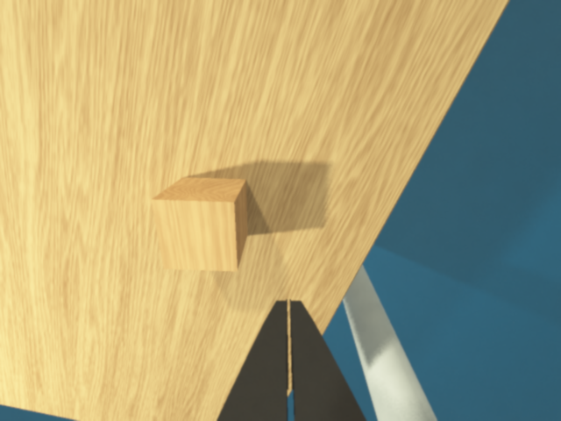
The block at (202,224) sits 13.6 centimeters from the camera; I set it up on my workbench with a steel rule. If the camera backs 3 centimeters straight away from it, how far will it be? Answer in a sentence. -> It works out to 16.6 centimeters.
